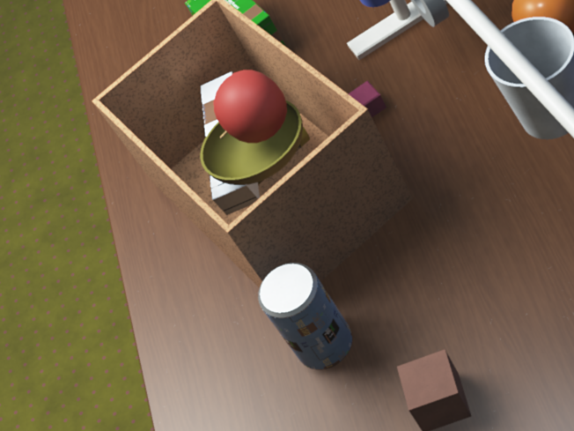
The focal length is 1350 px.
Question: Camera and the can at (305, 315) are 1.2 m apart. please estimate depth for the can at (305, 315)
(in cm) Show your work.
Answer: Distance from the camera ≈ 120.0 cm, as given
So the depth is 120.0 cm.
